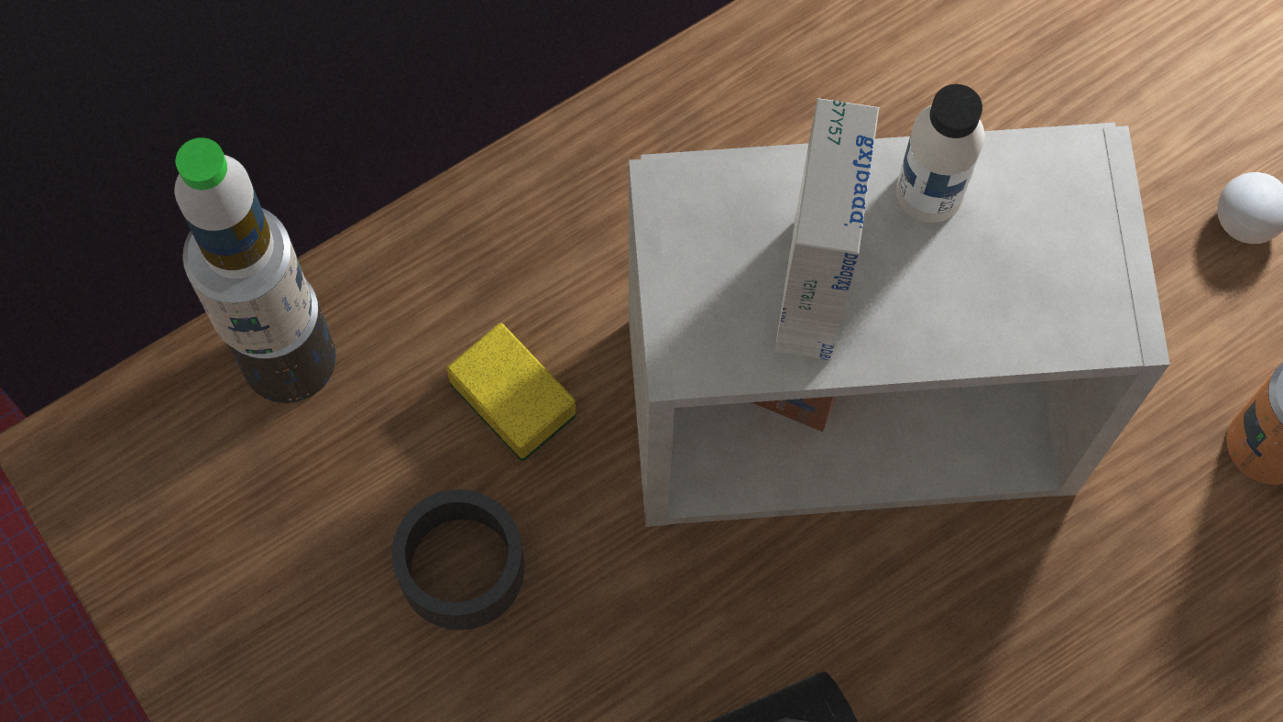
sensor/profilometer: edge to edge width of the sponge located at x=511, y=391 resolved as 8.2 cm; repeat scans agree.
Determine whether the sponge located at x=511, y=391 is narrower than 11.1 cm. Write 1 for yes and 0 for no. 1
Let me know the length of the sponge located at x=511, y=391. Roughly 12.4 cm.
